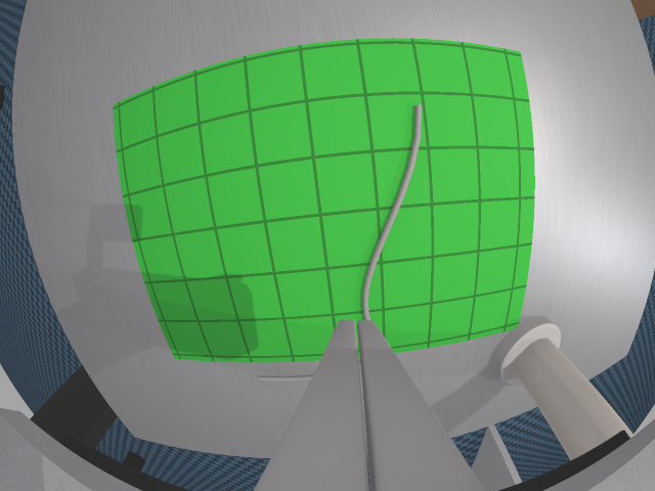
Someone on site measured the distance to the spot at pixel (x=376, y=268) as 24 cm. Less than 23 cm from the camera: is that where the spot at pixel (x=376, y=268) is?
no
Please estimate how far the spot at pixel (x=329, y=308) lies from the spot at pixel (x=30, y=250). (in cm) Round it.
193 cm
